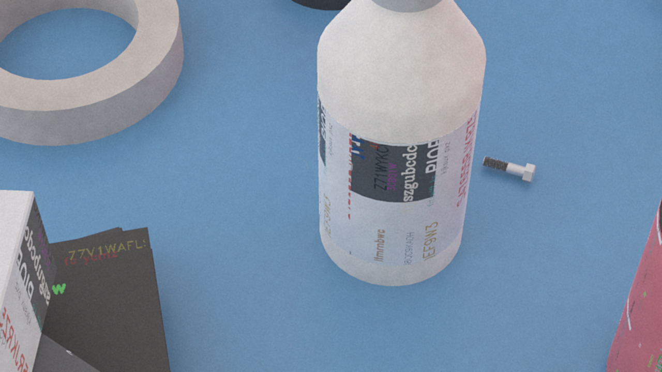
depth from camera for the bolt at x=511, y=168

0.544 meters

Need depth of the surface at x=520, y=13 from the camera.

0.618 meters

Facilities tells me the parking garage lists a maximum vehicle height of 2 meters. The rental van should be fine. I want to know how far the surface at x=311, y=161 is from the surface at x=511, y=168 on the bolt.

0.092 meters

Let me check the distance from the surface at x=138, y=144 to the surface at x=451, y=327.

0.173 meters

